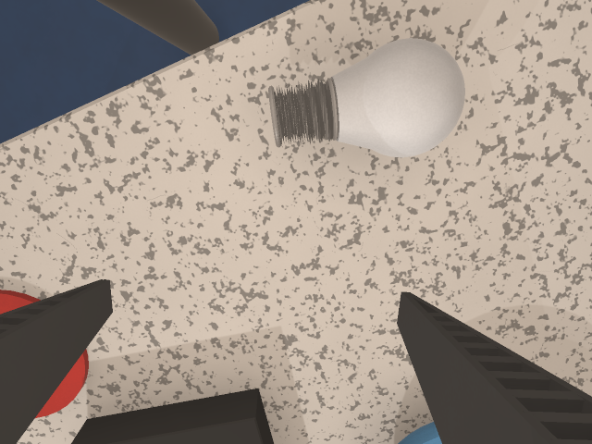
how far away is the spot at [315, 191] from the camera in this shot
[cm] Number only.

18

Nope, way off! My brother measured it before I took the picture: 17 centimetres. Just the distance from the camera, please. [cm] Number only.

17

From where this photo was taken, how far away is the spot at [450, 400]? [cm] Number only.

7

